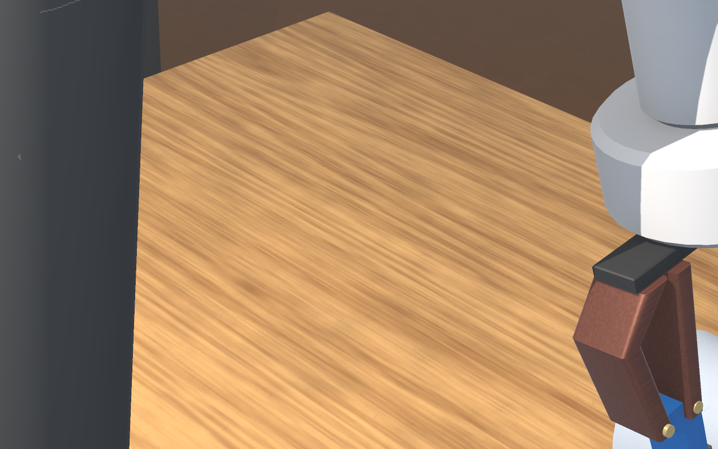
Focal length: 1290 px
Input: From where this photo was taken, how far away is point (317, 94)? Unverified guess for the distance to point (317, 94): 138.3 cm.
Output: About 123.4 cm
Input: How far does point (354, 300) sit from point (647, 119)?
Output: About 53.9 cm
